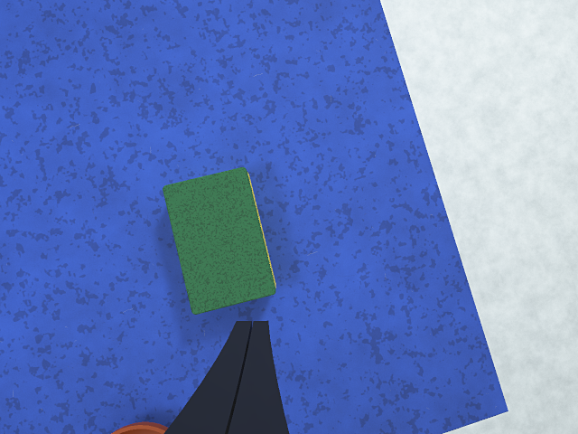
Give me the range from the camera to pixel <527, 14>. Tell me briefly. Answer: Maybe 1210 mm.
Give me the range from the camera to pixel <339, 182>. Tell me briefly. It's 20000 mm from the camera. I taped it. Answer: 20000 mm can't be right. It looks like about 290 mm.
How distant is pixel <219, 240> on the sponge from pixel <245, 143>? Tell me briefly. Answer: Close to 92 mm.
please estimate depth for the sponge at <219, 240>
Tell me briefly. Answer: Estimated at 254 mm.
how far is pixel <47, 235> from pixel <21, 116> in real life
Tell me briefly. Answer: That's roughly 107 mm.
